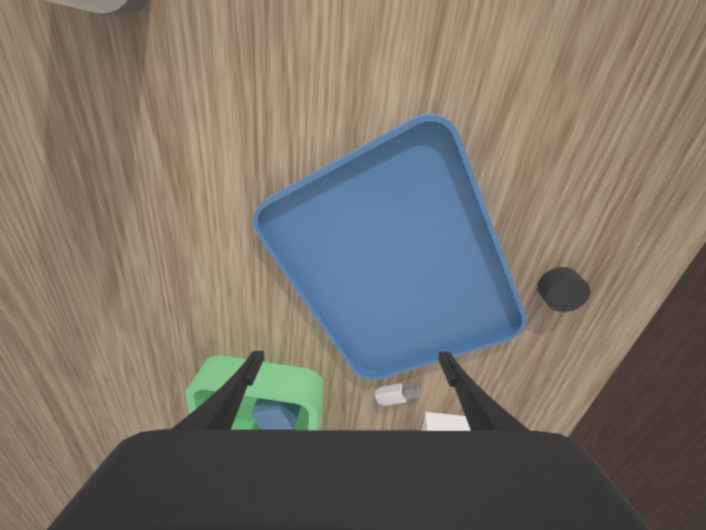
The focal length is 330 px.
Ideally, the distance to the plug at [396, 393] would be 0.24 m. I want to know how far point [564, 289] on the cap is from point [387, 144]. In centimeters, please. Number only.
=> 16.2
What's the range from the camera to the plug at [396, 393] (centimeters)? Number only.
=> 31.1
